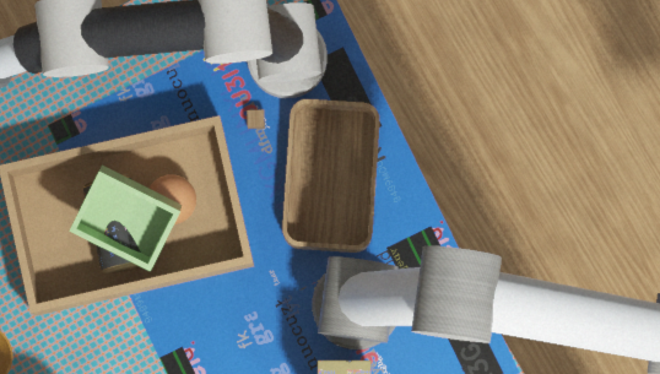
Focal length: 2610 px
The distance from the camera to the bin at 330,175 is 11.6 feet.
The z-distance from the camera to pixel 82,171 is 11.6 feet.
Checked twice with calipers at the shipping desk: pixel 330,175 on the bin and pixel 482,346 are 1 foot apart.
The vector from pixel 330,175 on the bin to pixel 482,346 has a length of 1 foot.
